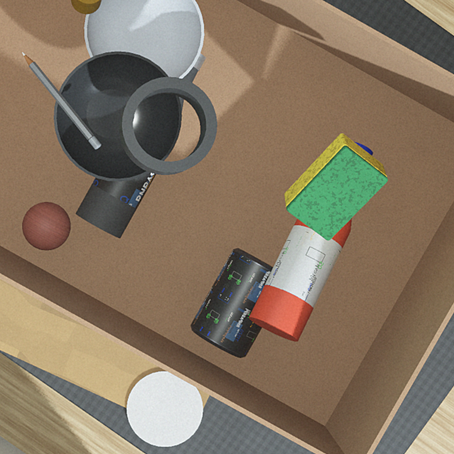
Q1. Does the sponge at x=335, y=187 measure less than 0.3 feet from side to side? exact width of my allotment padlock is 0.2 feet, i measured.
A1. Yes

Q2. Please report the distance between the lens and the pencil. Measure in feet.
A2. 4 feet

